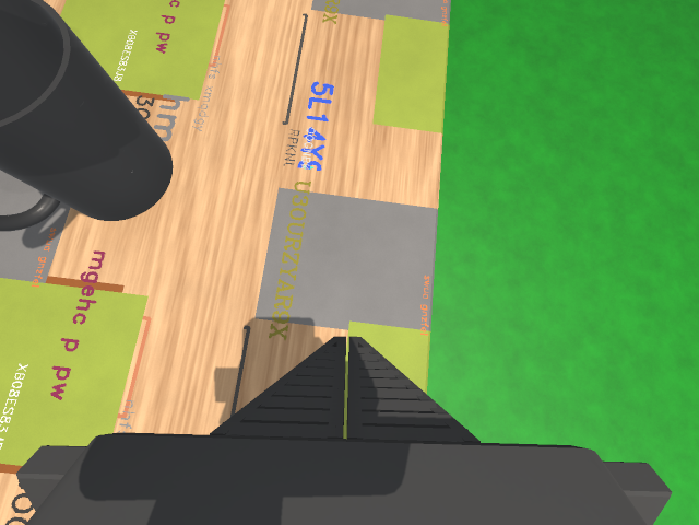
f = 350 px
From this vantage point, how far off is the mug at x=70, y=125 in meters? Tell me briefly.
Estimated at 0.174 m.
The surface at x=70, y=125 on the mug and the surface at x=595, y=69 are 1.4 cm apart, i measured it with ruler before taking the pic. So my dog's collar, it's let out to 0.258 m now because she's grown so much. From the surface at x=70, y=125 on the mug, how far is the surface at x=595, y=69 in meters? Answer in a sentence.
That 1.4 cm doesn't fit this picture. I'd estimate 1.436 m.
